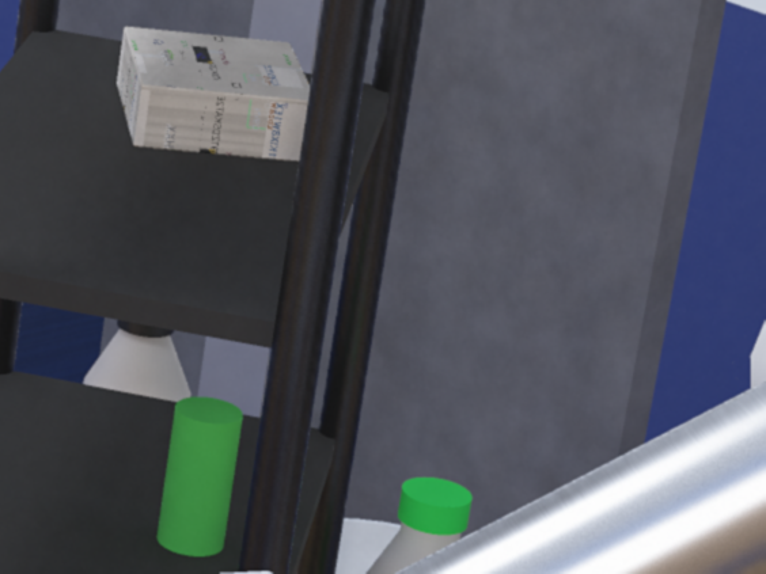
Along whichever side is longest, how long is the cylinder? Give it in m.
0.06 m

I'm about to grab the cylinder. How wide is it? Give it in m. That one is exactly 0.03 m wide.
0.03 m

